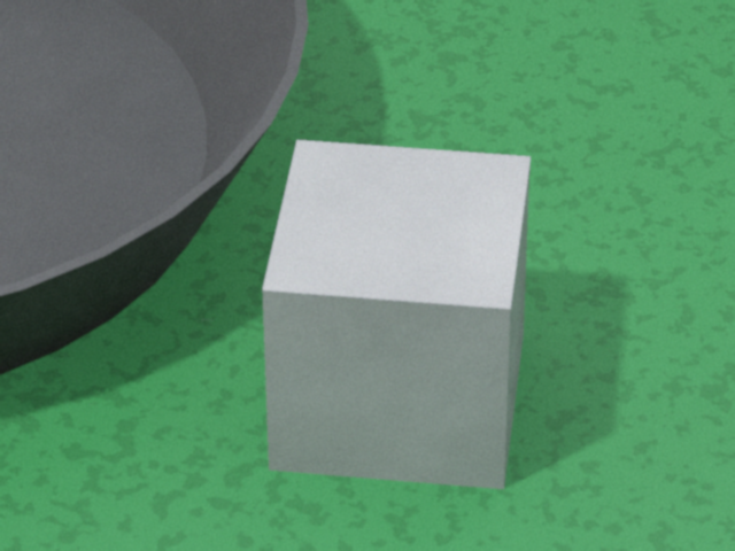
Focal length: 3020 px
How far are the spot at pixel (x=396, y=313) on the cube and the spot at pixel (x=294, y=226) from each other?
about 3.5 centimetres
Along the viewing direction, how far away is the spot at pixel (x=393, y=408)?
about 68.1 centimetres
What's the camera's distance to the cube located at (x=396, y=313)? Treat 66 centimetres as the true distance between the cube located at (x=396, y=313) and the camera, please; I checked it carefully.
66 centimetres
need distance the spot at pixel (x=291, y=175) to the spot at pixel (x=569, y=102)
about 13.4 centimetres
